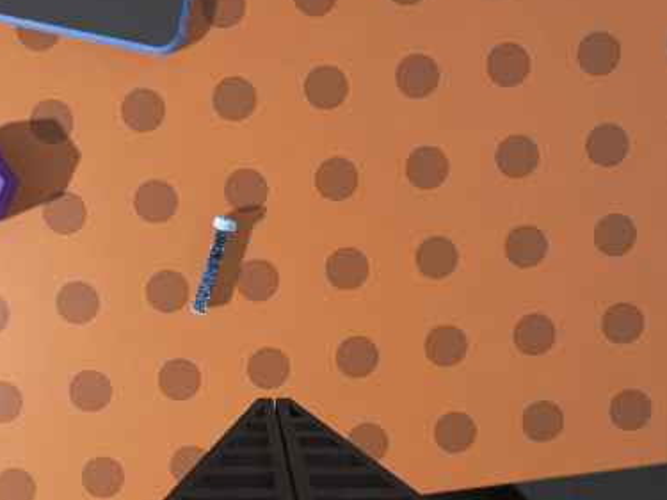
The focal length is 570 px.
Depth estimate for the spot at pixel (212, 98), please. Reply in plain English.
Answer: Around 238 mm.
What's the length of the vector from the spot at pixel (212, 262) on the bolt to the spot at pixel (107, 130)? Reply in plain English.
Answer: I'd say 72 mm.
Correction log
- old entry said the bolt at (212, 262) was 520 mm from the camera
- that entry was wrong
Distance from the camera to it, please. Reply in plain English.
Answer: Somewhere near 239 mm.
